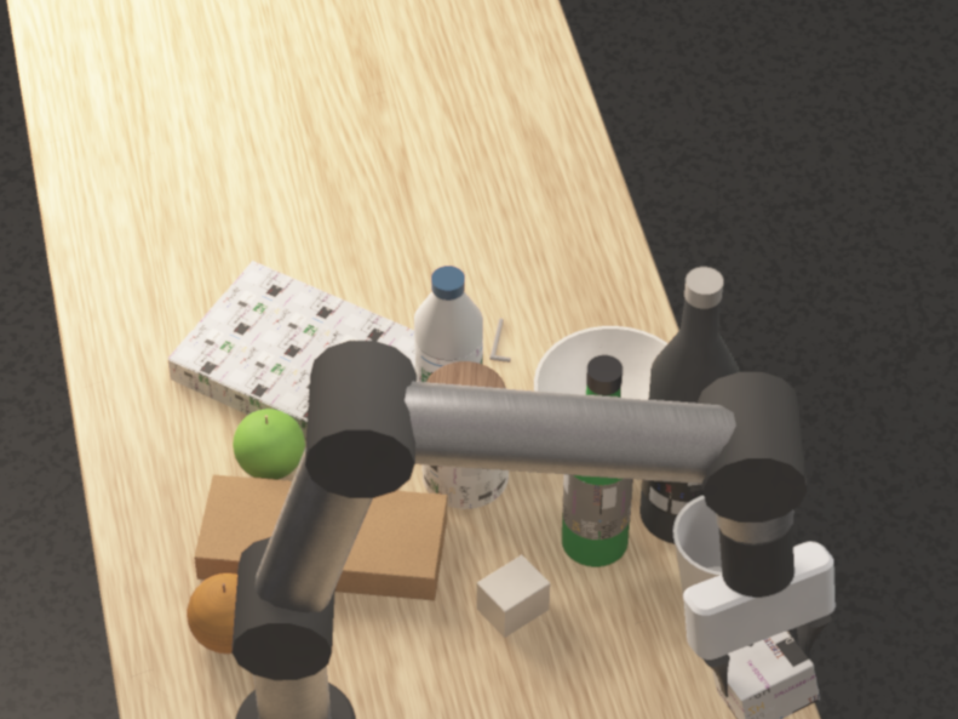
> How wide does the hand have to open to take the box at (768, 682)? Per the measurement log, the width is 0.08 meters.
0.08 meters wide.
